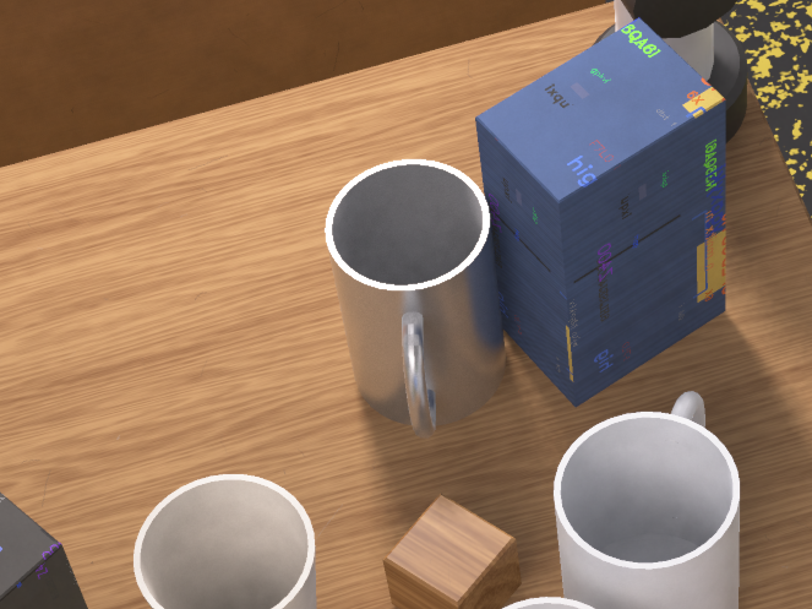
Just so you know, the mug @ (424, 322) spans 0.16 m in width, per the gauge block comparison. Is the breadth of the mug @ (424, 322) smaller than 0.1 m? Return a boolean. False
